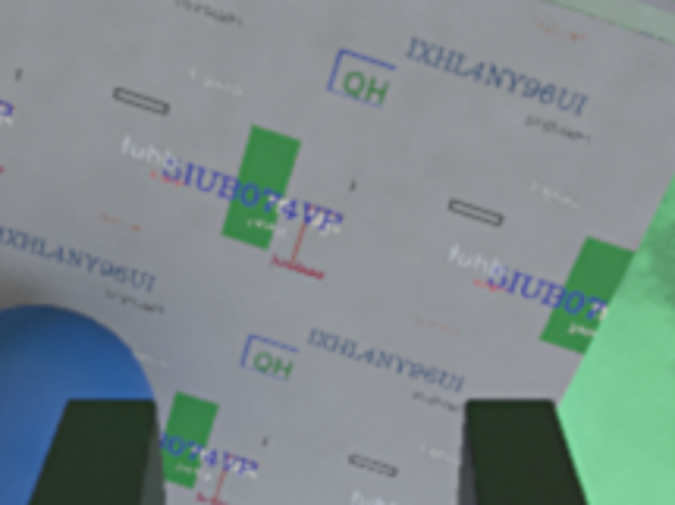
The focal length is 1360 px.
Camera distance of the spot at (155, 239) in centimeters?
22.2
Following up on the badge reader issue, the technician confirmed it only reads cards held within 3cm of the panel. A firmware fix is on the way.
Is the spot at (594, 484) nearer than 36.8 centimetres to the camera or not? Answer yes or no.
Yes
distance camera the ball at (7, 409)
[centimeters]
20
